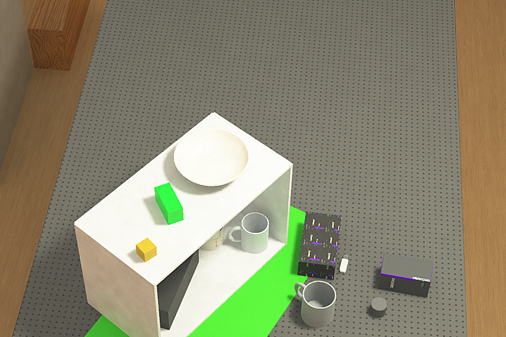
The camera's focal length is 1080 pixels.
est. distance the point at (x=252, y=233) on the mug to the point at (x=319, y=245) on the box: 0.6 feet
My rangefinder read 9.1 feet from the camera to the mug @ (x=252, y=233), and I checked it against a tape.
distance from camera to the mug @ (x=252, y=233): 9.1 feet
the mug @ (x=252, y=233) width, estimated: 0.3 feet
